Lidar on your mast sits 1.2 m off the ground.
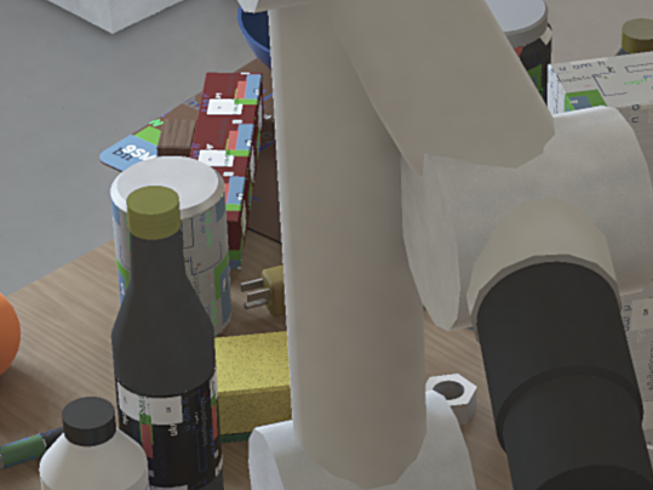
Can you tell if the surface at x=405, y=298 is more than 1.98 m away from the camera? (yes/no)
no
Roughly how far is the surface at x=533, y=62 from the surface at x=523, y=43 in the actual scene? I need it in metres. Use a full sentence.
A string stretched from the surface at x=533, y=62 to the surface at x=523, y=43 would measure 0.02 m.
